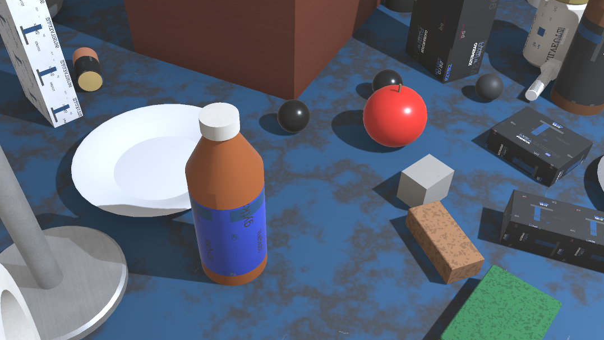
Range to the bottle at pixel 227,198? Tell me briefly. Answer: It's 41 cm away.
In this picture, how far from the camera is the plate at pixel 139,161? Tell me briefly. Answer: 61 cm, roughly.
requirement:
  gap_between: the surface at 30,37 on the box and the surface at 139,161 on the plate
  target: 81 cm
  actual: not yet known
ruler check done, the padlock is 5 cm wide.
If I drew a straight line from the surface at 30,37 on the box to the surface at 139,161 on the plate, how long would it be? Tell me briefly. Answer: 17 cm or so.
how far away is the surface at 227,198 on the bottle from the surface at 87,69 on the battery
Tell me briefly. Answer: approx 38 cm
